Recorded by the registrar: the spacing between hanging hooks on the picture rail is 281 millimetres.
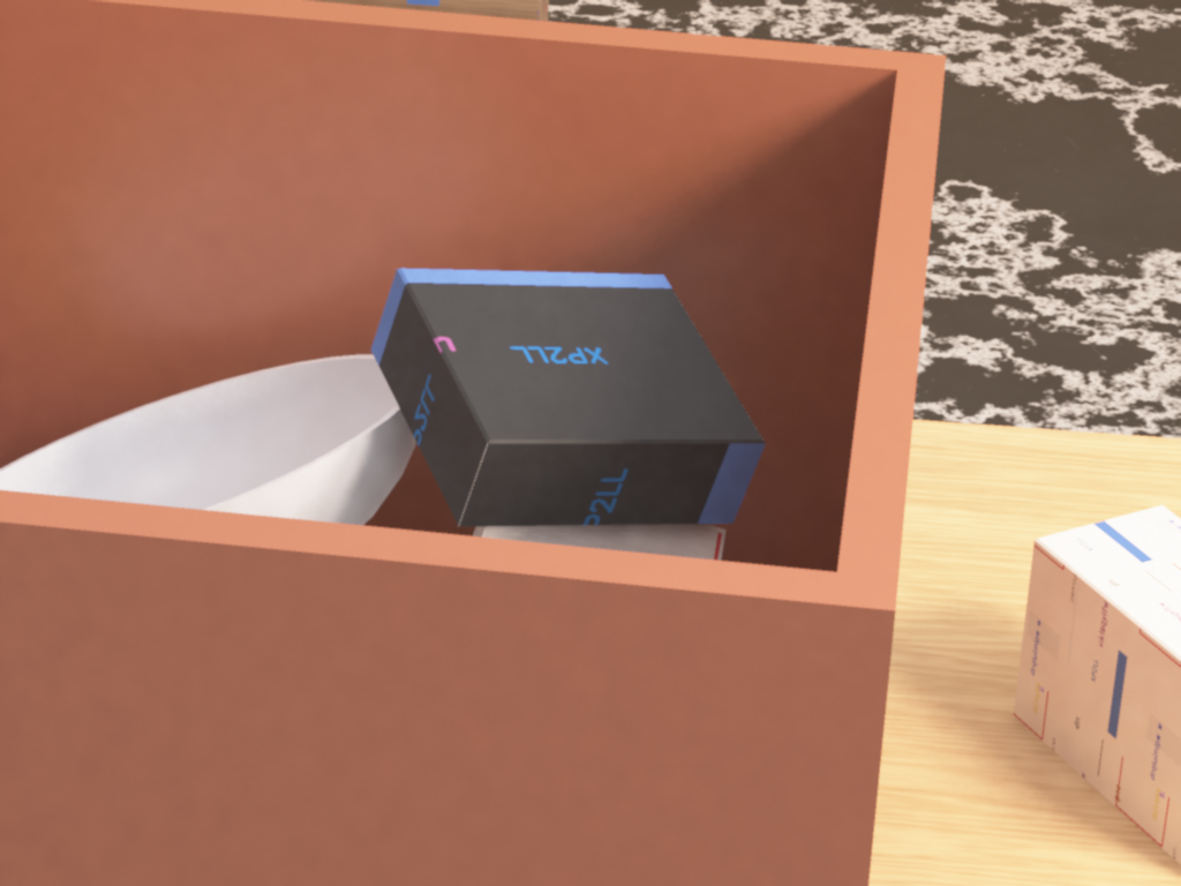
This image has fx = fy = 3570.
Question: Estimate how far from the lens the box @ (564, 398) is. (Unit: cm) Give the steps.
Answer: Actual span: about 9.2 cm
Edge pixels: (395, 398), (737, 398)
Span in pixels = 737 - 395 = 342 px
Depth = focal length * actual span / span in pixels = 3570 * 9.2 / 342 = 96.0 cm
